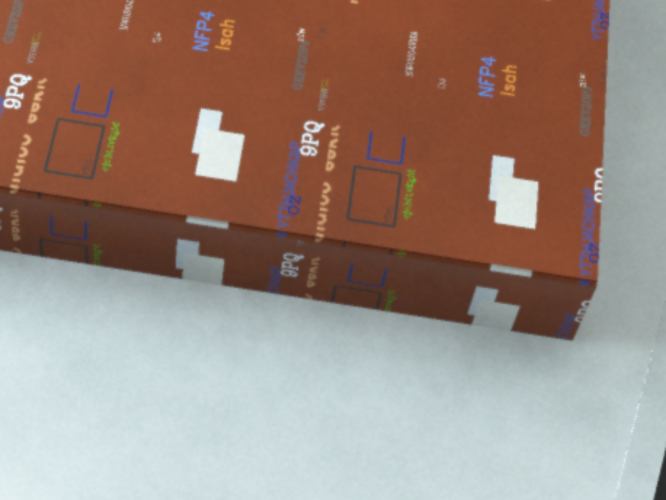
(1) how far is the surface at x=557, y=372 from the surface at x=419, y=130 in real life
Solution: Roughly 60 millimetres
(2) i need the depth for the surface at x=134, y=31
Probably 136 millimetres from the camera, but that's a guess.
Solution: Roughly 398 millimetres
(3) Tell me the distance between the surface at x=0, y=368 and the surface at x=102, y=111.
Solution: Roughly 58 millimetres
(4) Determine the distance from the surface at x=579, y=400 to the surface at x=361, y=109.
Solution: Roughly 78 millimetres
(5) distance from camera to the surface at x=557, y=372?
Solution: Roughly 391 millimetres
